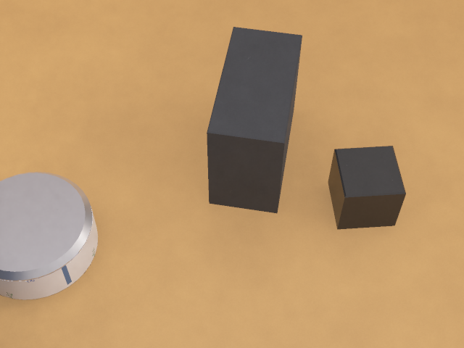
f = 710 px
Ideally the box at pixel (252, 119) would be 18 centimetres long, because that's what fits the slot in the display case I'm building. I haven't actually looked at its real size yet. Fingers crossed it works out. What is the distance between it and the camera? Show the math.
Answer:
Physical size ≈ 12.7 cm
Endpoints: (236, 207), (264, 30)
Size in pixels = √((264 − 236)² + (207 − 30)²) = 179 px
Depth = focal length × physical size ÷ size in pixels = 710 × 12.7 ÷ 179 = 50.4 cm
